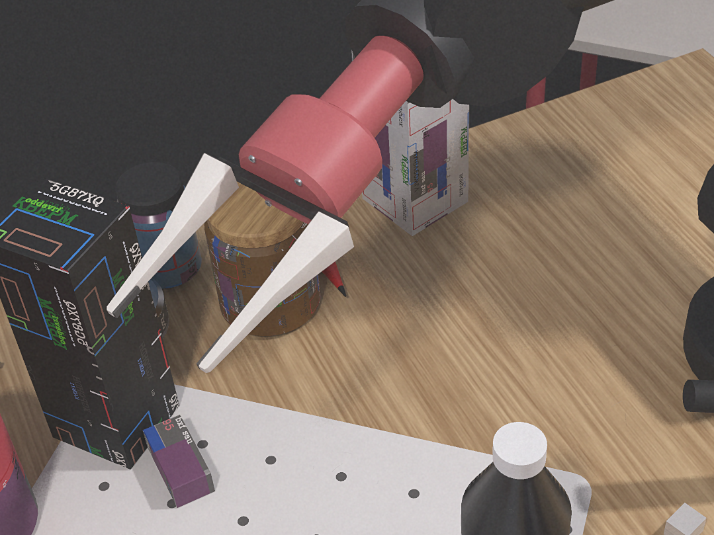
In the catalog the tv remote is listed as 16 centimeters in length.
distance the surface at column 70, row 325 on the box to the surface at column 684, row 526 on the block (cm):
45
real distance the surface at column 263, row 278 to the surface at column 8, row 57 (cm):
185
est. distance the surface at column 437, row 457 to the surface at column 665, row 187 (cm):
38
